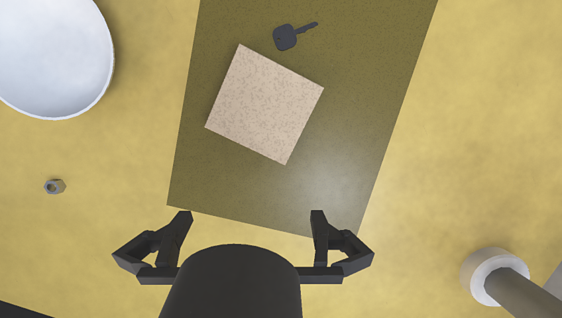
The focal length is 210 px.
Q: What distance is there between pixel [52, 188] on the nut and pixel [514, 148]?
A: About 0.665 metres apart.
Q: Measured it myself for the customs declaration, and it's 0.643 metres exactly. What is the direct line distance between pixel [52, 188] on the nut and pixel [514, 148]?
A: It's 0.643 metres.
